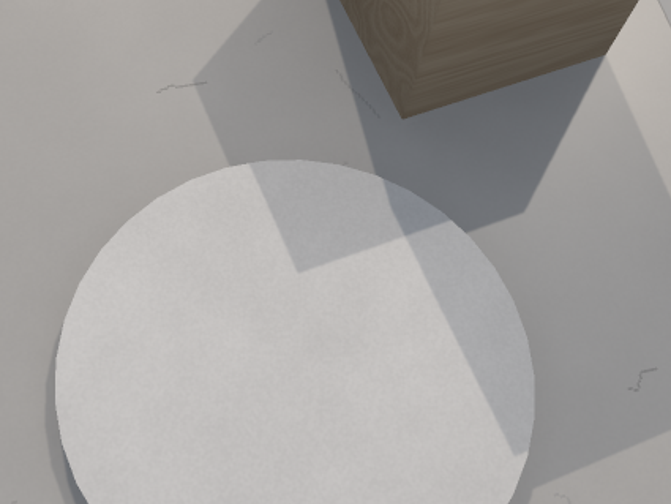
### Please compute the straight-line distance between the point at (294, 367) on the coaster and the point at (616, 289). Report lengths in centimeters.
6.9

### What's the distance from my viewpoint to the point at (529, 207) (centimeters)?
20.9

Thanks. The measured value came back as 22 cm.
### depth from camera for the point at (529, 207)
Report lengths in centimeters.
22

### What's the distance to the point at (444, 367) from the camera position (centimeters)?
19.7

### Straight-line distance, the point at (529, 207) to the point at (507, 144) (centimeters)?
1.6

